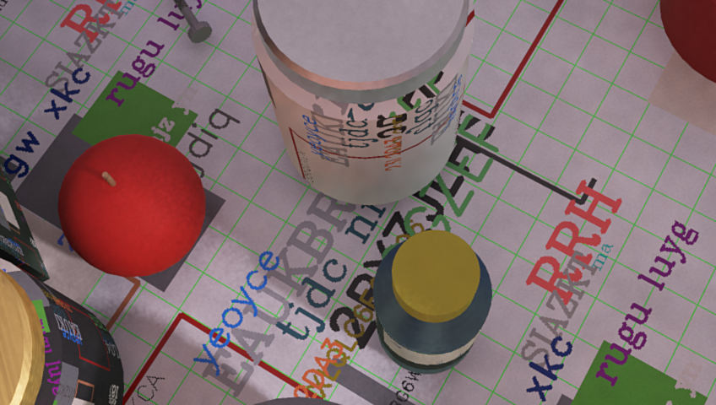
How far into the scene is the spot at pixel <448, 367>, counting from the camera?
372mm
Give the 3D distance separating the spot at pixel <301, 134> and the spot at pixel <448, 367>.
119mm
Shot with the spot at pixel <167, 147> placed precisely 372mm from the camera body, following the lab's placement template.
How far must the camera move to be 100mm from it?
272mm
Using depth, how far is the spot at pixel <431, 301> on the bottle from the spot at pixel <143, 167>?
138mm
